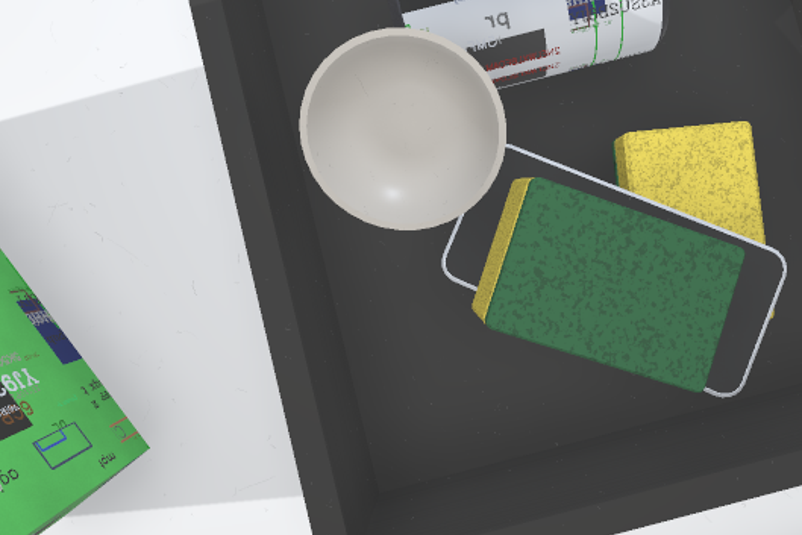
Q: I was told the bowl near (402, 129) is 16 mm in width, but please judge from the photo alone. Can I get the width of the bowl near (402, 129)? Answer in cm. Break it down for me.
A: Distance ≈ 27.0 cm
Endpoints: (329, 55), (476, 202)
Size in pixels = √((476 − 329)² + (202 − 55)²) = 208 px
Focal length ≈ 660 px
Physical size = distance × size in pixels / focal length = 27.0 × 208 / 660 = 8.5 cm
